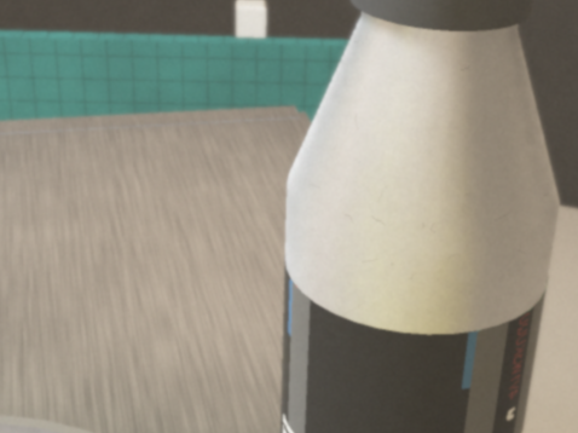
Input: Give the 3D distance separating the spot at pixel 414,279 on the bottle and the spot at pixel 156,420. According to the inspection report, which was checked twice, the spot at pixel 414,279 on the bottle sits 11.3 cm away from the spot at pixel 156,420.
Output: 11.3 cm
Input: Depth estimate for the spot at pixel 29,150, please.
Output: approximately 35.3 cm
